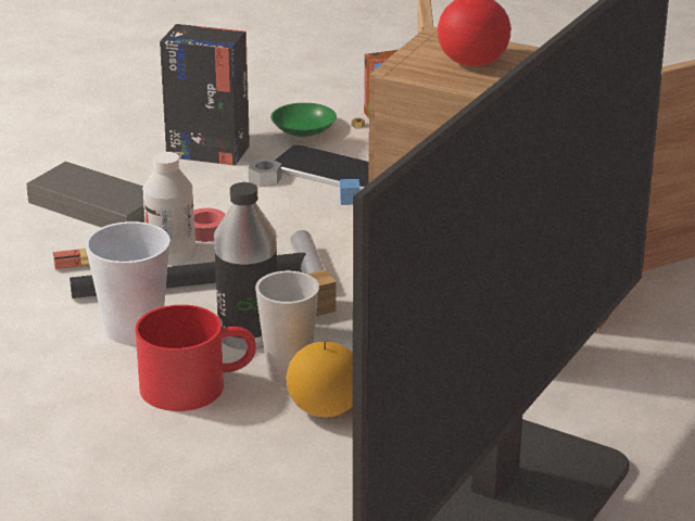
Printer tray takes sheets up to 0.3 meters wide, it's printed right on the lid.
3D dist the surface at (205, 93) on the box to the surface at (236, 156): 0.1 meters.
